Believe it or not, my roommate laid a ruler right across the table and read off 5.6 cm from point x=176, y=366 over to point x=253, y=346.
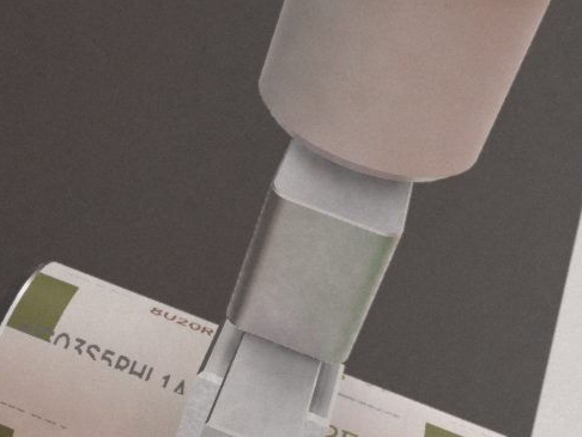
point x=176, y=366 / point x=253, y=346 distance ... 5.6 cm.
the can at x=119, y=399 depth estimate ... 24.6 cm.
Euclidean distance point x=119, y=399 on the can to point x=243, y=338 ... 5.8 cm.
